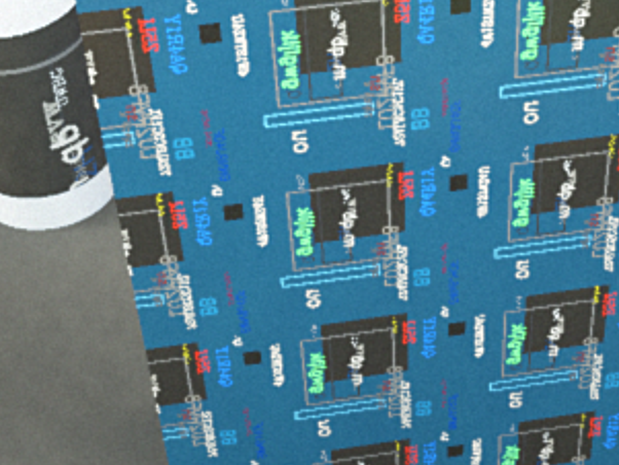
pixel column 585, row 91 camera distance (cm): 34
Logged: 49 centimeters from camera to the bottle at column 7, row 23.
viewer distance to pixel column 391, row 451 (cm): 44
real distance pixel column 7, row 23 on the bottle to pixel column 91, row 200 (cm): 9
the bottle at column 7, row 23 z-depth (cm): 49
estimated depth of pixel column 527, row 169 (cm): 37
